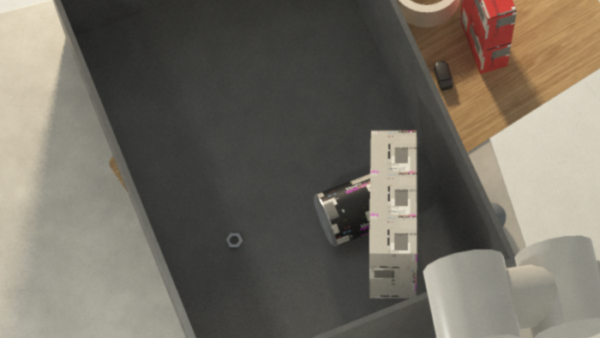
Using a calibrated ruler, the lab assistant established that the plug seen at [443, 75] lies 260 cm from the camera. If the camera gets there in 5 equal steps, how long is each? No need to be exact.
It works out to 52 cm.
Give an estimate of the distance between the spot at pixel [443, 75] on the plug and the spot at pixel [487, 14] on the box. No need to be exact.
17 cm
